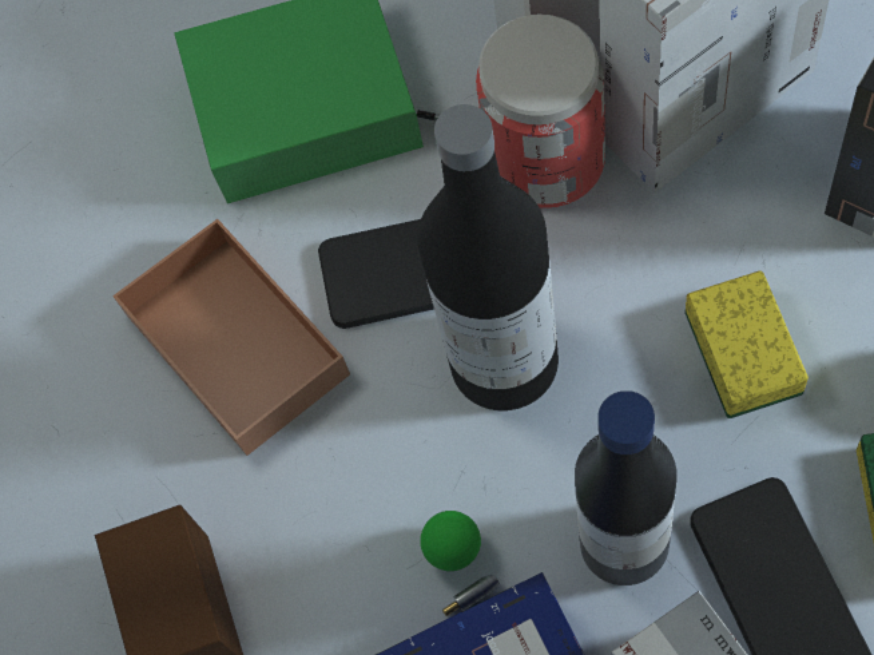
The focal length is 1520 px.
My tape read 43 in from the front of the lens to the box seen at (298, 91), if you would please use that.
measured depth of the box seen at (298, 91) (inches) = 43
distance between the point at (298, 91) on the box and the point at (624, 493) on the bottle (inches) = 17
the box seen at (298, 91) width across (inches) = 6
